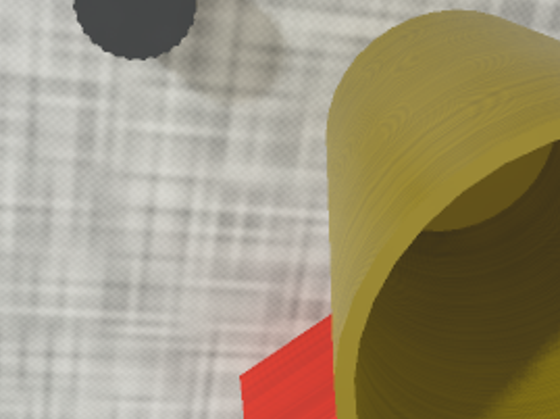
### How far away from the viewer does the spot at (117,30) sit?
17.6 centimeters

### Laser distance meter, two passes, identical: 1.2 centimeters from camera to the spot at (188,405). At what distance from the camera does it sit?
1.2 centimeters can't be right. It looks like about 24.7 centimeters.

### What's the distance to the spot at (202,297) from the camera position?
23.1 centimeters

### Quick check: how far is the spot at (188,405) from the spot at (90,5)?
11.8 centimeters

